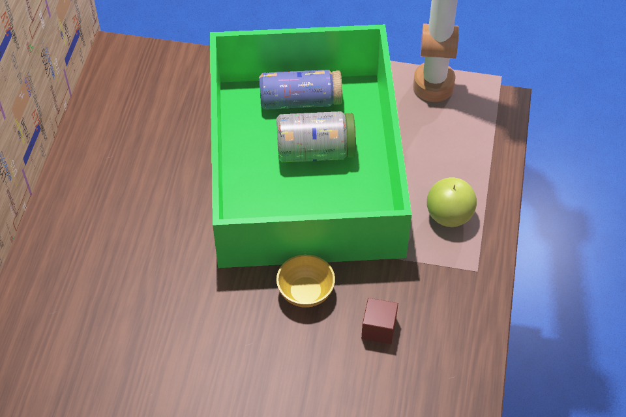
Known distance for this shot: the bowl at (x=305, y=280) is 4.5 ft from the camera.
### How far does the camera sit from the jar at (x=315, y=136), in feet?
4.7

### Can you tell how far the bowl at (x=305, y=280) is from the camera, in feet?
4.5

